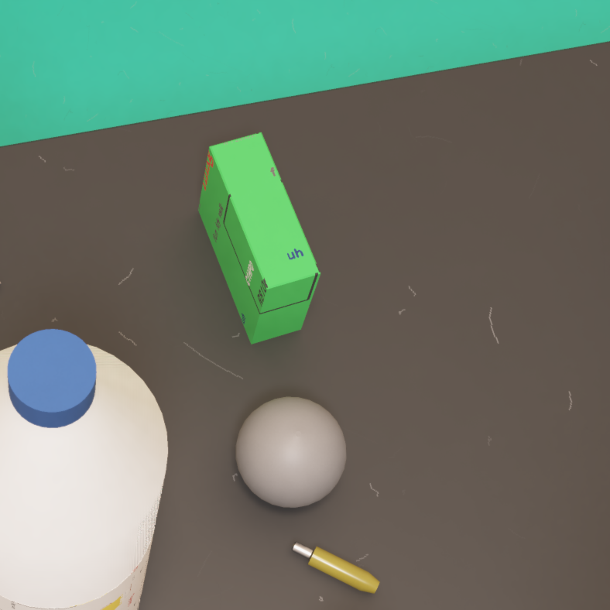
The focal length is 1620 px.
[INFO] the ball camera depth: 31.7 inches
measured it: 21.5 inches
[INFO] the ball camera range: 21.5 inches
